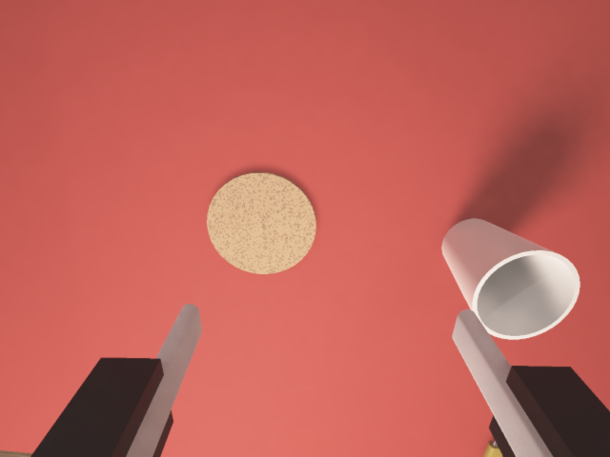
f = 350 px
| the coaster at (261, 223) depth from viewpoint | 296 mm |
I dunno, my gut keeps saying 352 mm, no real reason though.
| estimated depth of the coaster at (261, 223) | 296 mm |
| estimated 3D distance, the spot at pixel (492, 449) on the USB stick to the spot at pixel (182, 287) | 393 mm |
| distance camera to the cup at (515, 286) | 275 mm |
